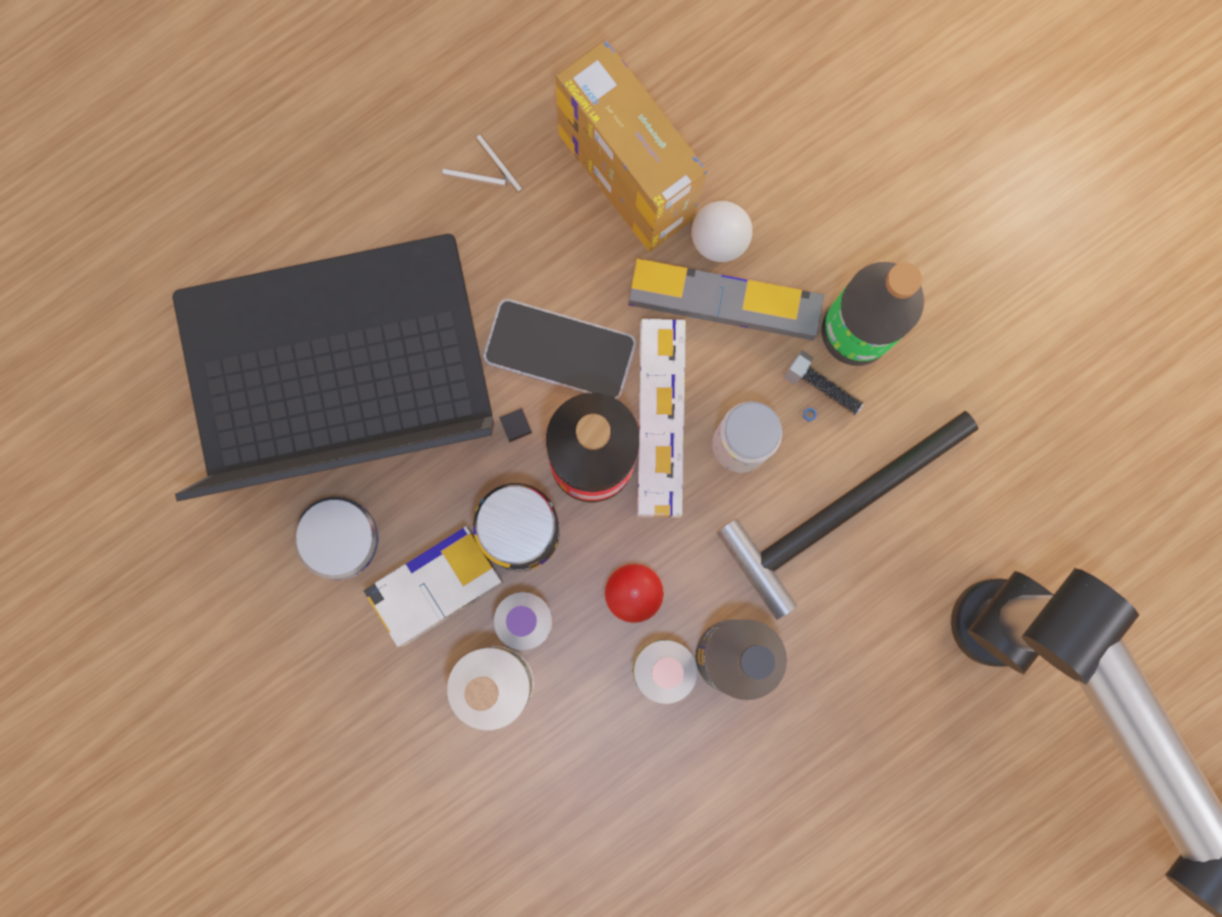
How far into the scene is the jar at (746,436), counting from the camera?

1.83 m

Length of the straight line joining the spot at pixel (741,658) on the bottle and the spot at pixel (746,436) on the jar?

0.26 m

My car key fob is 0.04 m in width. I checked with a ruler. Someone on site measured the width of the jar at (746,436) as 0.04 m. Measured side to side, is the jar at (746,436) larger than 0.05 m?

no

